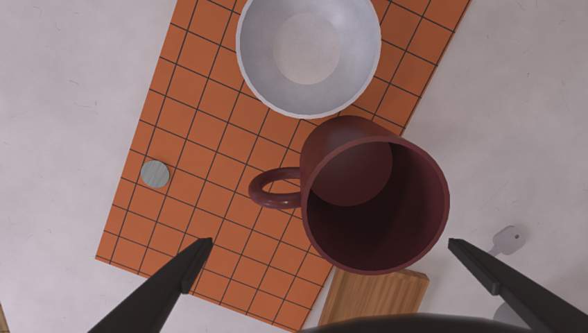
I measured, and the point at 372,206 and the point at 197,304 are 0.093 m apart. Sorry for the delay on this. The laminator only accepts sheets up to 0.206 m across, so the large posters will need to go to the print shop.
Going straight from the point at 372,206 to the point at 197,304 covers 0.093 m.
